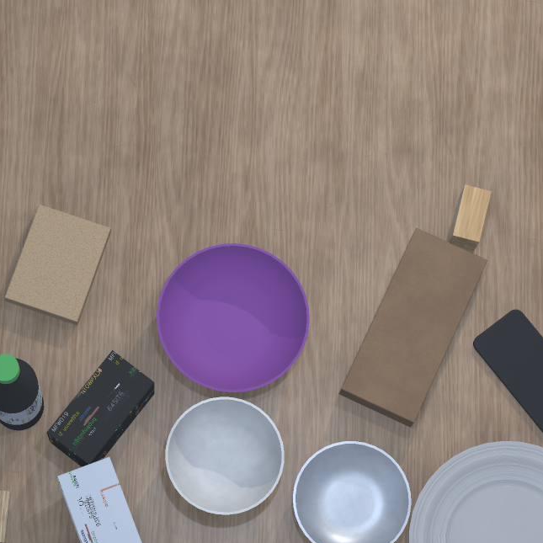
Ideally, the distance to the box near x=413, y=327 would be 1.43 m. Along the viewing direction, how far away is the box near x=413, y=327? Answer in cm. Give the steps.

Physical span: about 22.3 cm
Endpoints: (375, 410), (451, 244)
Span in the image = sqrt((451 - 375)^2 + (410 - 244)^2) = 183 px
Focal length: about 1990 px
Distance = focal length * physical span / span in the image = 1990 * 22.3 / 183 = 242.5 cm
